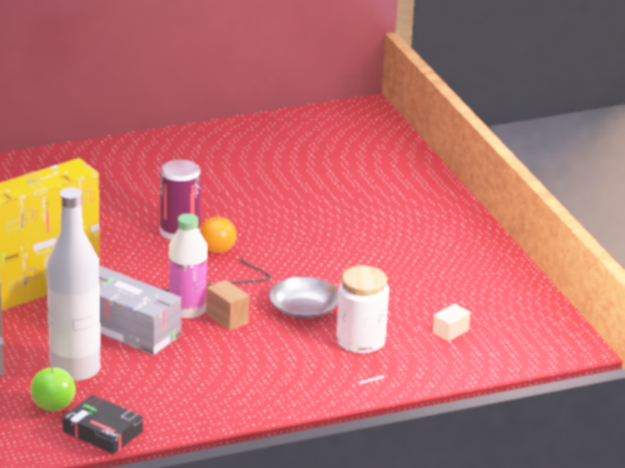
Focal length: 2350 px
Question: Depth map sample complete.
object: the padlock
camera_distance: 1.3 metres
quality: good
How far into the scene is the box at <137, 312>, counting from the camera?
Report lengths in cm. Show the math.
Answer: True size ≈ 13.5 cm
Endpoints: (99, 299), (181, 331)
Size in the image = √((181 - 99)² + (331 - 299)²) = 88 px
Distance = focal length · true size / size in the image = 2350 · 13.5 / 88 = 360.5 cm
